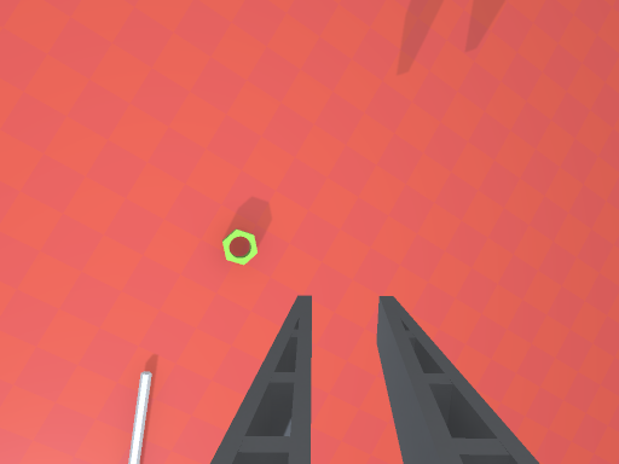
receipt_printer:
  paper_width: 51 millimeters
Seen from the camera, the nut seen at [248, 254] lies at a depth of 174 millimeters.
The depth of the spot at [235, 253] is 179 millimeters.
